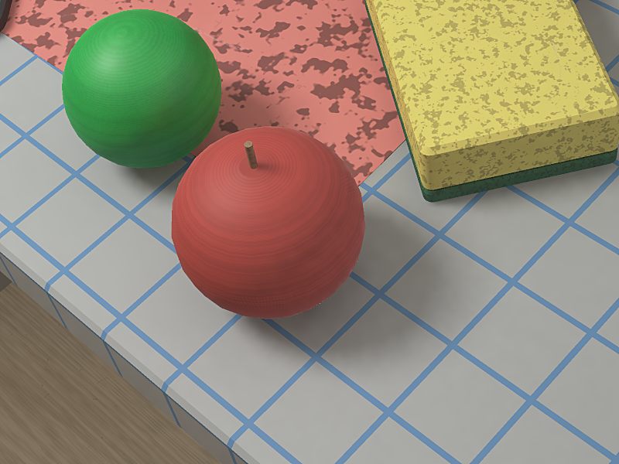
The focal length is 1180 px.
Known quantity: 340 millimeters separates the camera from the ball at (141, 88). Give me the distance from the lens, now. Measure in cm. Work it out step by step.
Distance ≈ 34.0 cm, as given
No estimate is needed, so the answer is 34.0 cm.
